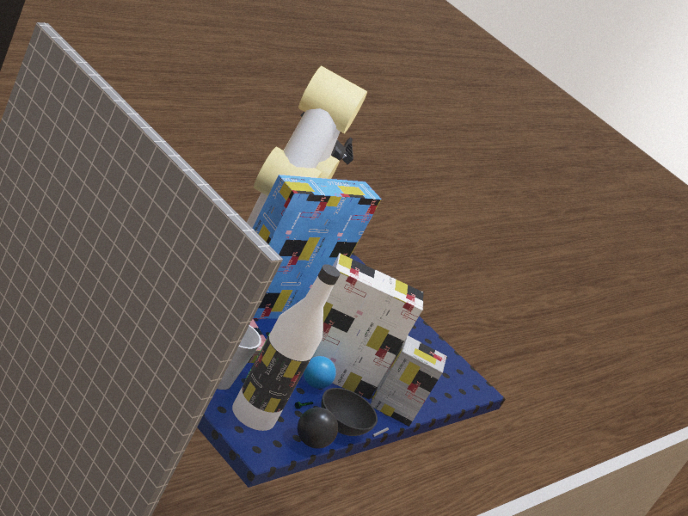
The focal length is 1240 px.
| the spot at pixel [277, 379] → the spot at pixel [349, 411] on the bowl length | 0.24m |
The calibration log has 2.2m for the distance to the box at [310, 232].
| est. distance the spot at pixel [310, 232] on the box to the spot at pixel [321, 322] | 0.31m |
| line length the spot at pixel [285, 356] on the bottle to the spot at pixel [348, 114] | 0.56m |
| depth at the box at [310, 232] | 2.2m |
